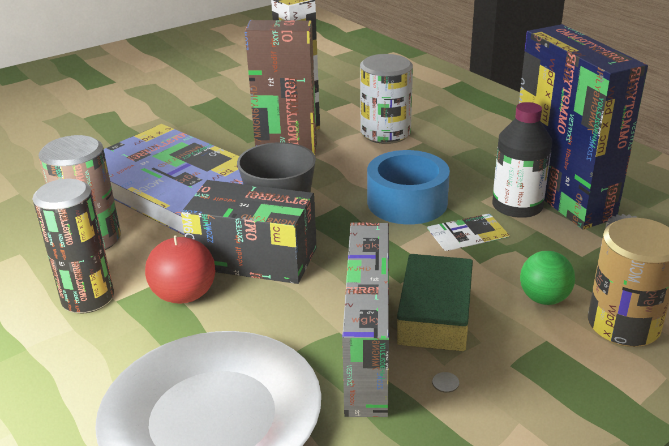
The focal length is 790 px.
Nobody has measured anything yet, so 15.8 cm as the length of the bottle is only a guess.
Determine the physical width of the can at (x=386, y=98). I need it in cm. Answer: 7.1 cm
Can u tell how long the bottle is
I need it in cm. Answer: 14.1 cm
